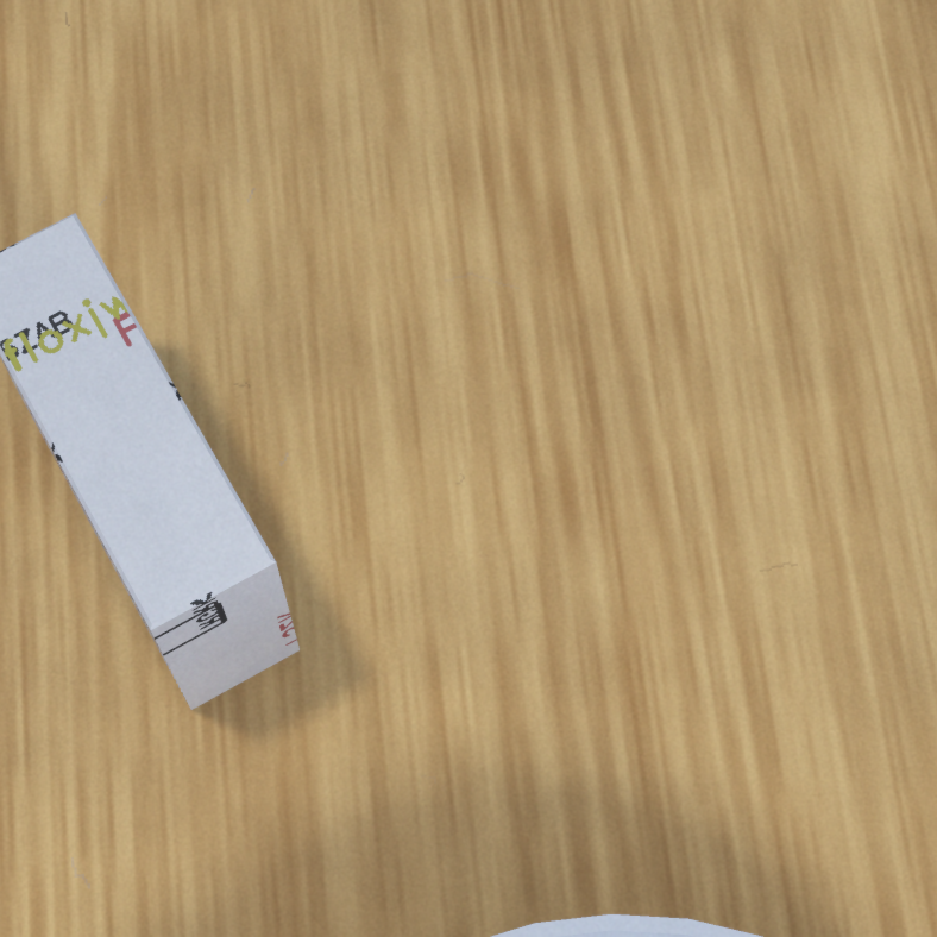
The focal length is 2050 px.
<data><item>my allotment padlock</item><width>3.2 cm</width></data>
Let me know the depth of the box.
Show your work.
Actual size ≈ 2.8 cm
Opposite edges: (73, 491), (197, 424)
Size in the image = √((197 − 73)² + (491 − 424)²) = 141 px
Distance from the camera = focal length × actual size ÷ size in the image = 2050 × 2.8 ÷ 141 = 40.7 cm
